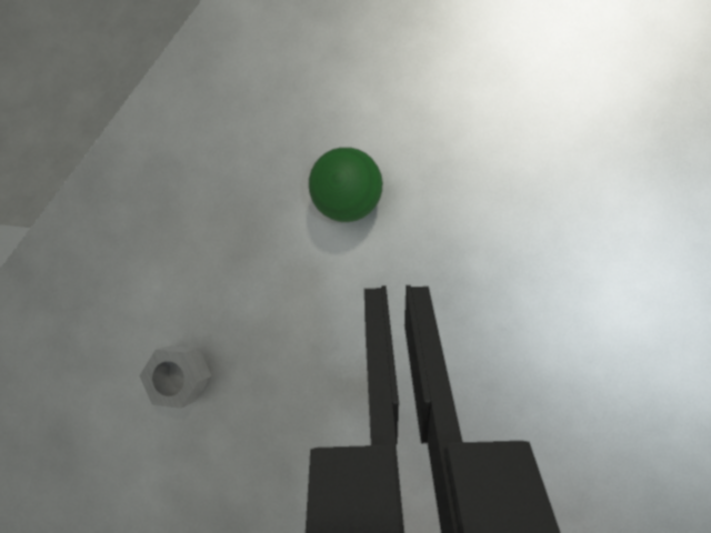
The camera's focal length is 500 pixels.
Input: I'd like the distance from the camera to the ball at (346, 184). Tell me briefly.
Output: Approximately 9.7 in.
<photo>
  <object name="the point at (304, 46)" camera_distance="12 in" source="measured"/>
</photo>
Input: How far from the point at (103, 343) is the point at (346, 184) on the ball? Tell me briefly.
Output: Straight line: 7.8 in.
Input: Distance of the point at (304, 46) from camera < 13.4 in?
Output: yes
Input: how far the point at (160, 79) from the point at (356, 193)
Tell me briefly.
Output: 6.5 in
